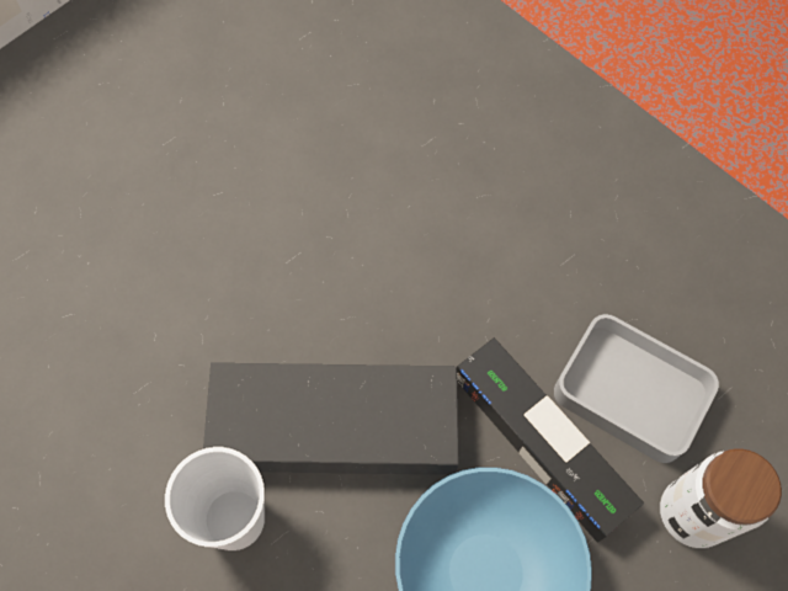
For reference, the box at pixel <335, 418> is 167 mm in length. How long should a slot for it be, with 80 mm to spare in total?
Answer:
247 mm
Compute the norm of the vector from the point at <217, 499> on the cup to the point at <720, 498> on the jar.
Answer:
319 mm
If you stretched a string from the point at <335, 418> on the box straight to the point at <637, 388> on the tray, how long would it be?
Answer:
215 mm
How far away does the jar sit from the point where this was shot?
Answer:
530 mm
